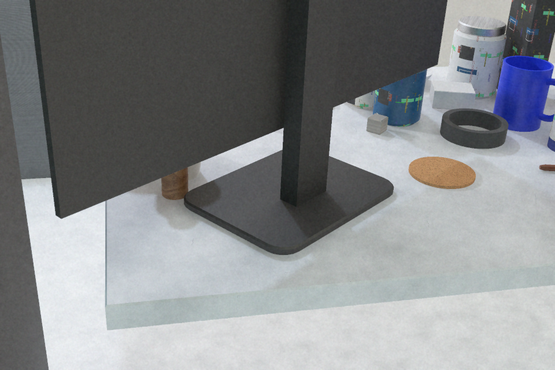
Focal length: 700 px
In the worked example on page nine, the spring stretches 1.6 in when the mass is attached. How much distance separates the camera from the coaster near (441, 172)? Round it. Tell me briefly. Depth: 36 in.
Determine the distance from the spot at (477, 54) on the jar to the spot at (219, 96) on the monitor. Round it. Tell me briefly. Straight line: 24 in.
